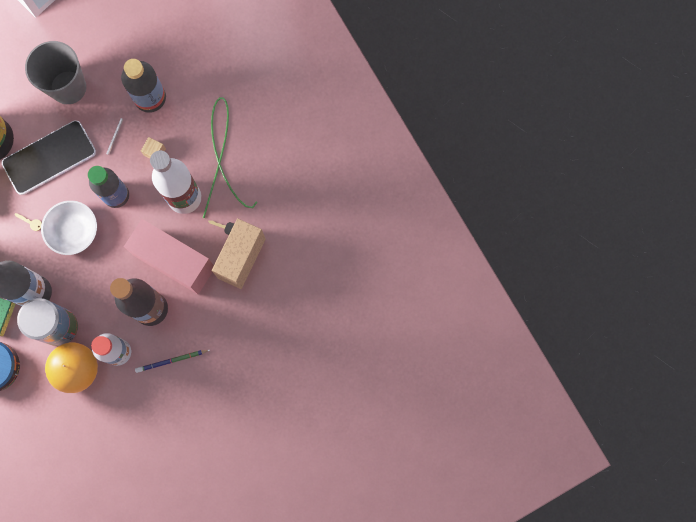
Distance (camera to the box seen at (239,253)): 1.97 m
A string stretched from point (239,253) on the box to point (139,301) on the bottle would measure 0.23 m.
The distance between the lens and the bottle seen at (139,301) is 1.85 m.
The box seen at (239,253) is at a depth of 1.97 m.
